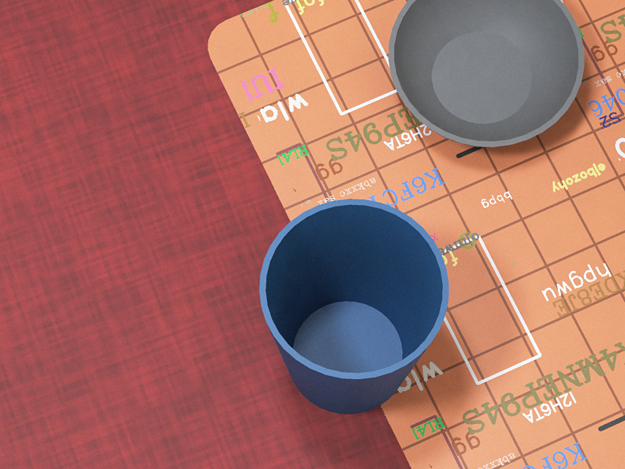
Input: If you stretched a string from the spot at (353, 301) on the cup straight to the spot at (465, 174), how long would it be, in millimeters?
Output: Close to 95 mm.
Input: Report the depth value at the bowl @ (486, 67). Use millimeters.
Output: I'd say 1233 mm.
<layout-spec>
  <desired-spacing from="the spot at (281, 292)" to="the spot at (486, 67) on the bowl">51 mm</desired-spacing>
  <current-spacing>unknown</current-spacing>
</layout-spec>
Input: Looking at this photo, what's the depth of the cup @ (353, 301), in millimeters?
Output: Looks like 1187 mm.
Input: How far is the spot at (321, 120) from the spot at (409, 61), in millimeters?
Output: Straight line: 57 mm.
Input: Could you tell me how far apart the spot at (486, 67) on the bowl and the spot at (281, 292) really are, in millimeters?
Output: Straight line: 196 mm.
